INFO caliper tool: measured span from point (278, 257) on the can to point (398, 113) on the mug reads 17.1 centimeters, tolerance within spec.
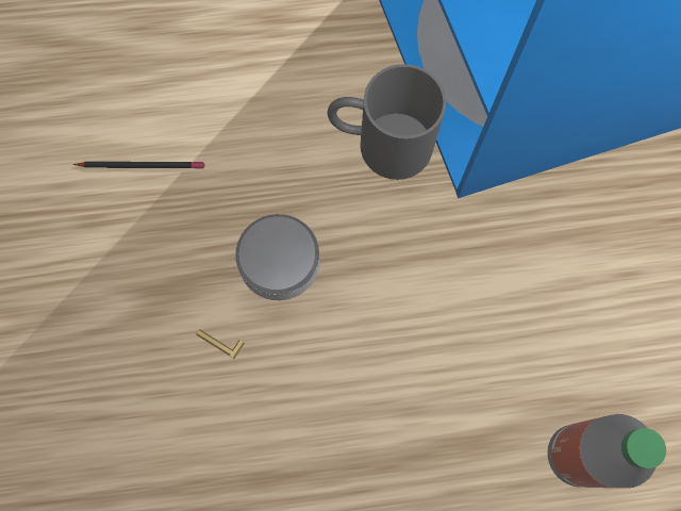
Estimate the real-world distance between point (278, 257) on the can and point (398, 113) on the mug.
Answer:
17.1 centimeters.
